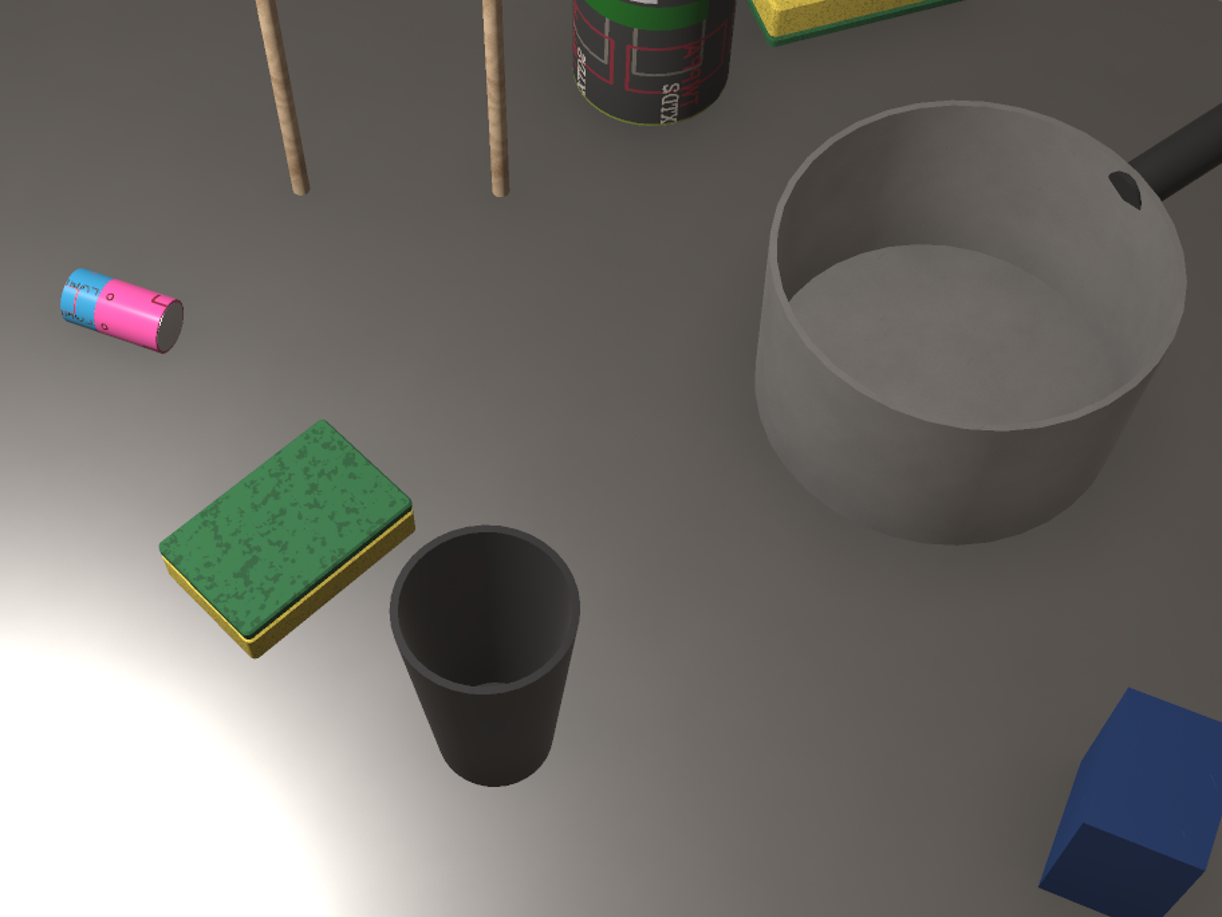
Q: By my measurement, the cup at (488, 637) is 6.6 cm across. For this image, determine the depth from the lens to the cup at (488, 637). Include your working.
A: True span = 6.6 cm, as given
Opposite edges: (395, 634), (567, 672)
Apparent span = √((567 - 395)² + (672 - 634)²) = 176 px
Focal length ≈ 1840 px
Distance = focal length · true span / apparent span = 1840 · 6.6 / 176 = 69.0 cm
